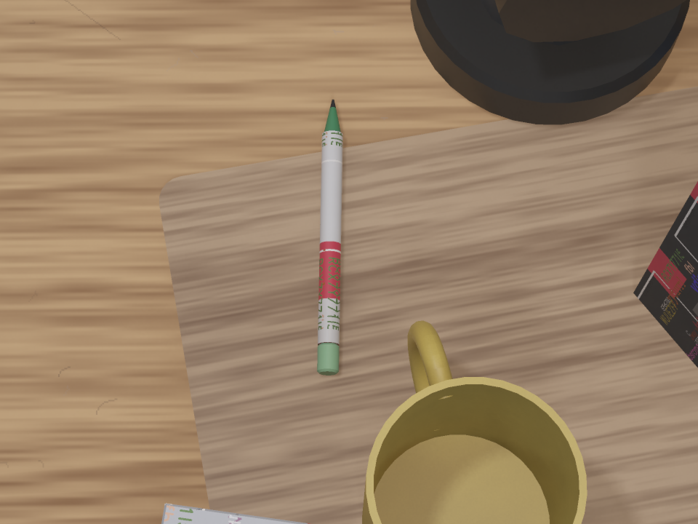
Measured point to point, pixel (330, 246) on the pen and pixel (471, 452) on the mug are 11.5 cm apart.
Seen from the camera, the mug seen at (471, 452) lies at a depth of 79.4 cm.
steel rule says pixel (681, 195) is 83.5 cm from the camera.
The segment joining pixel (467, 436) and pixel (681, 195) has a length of 15.6 cm.
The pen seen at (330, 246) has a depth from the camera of 81.6 cm.
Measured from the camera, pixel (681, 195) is 83.5 cm away.
